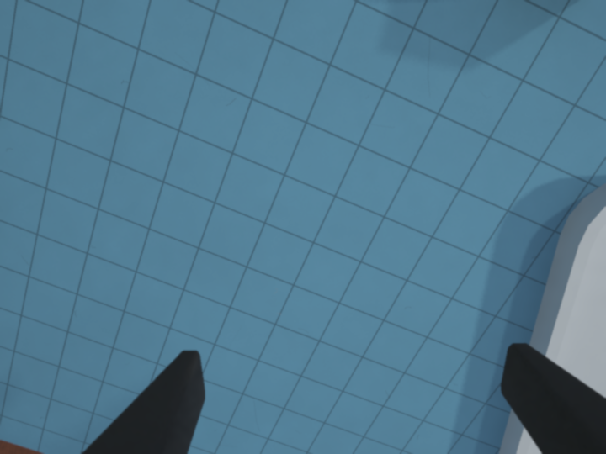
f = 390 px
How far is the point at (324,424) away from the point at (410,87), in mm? 175
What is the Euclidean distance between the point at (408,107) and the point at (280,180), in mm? 60
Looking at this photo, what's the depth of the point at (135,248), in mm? 182
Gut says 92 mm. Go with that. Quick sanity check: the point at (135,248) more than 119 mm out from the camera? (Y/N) Y
